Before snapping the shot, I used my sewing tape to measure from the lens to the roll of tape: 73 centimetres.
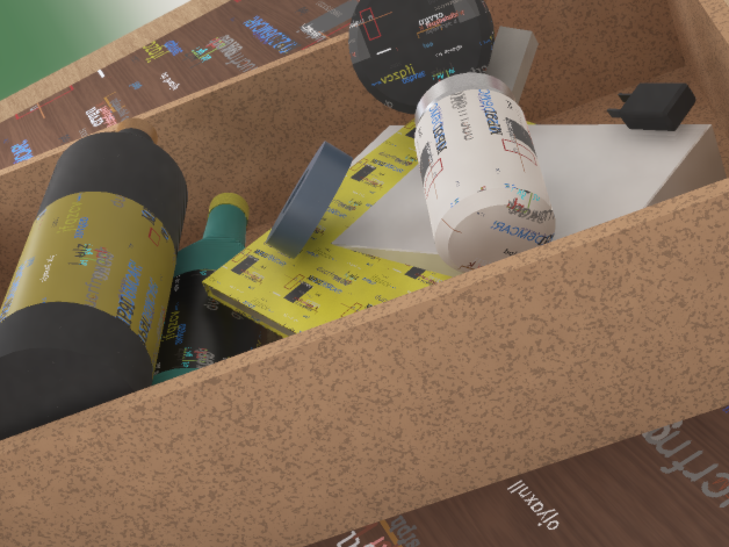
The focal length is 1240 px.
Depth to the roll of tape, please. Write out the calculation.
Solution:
Depth = 73.0 cm (from the question)
There's nothing to calculate: the depth is 73.0 cm.
